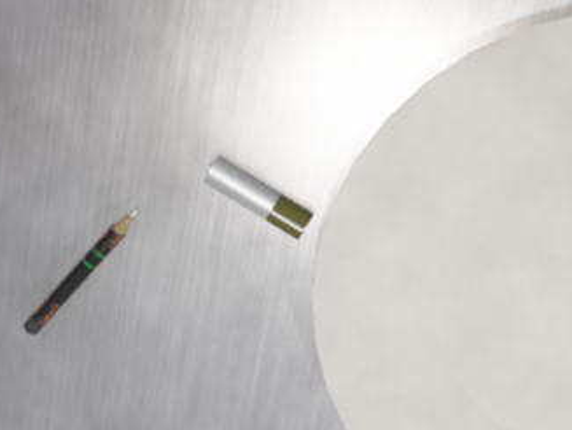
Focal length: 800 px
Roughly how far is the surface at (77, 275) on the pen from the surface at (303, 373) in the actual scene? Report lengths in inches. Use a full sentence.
The Euclidean distance from the surface at (77, 275) on the pen to the surface at (303, 373) measures 4.6 inches.
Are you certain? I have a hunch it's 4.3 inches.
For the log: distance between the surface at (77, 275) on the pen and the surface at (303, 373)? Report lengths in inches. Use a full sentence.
The direct distance between the surface at (77, 275) on the pen and the surface at (303, 373) works out to 4.6 inches.
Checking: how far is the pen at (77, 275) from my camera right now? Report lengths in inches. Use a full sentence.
The pen at (77, 275) sits 15.1 inches from the camera.
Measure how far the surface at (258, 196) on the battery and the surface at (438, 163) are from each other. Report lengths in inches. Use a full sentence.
The 3D distance between the surface at (258, 196) on the battery and the surface at (438, 163) comes to 3.1 inches.
